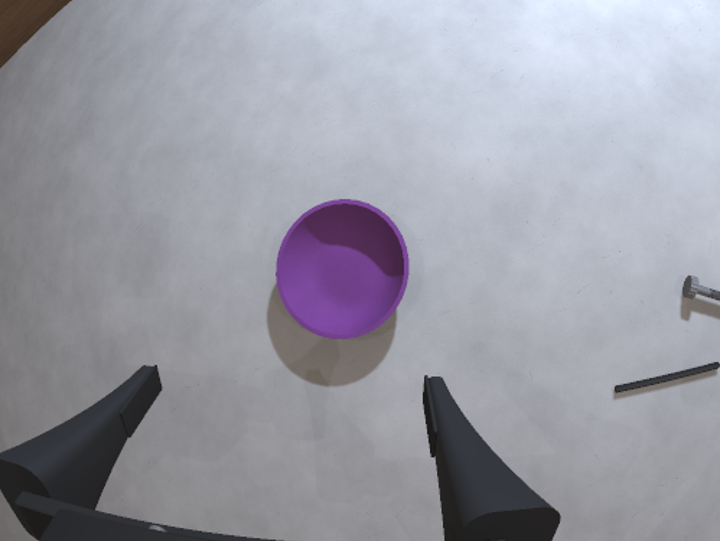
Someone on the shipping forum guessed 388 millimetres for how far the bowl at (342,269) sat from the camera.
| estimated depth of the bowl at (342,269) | 304 millimetres |
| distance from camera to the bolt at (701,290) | 228 millimetres |
